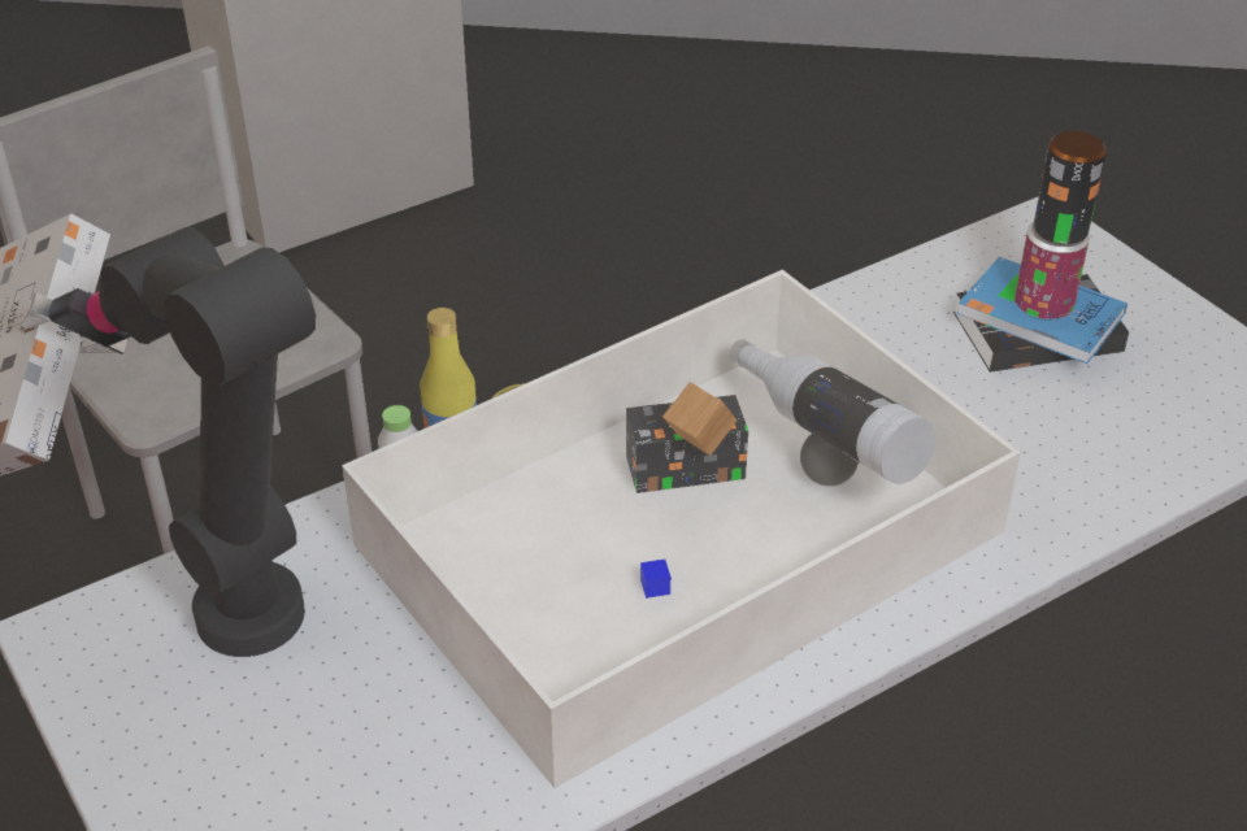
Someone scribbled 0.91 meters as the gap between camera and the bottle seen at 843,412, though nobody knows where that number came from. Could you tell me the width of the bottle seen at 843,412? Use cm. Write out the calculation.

Distance from the camera: about 186.8 cm
Opposite edges: (813, 433), (846, 376)
Size in pixels = sqrt((846 - 813)^2 + (433 - 376)^2) = 66 px
Focal length: about 1720 px
Physical size = distance from the camera * size in pixels / focal length = 186.8 * 66 / 1720 = 7.2 cm
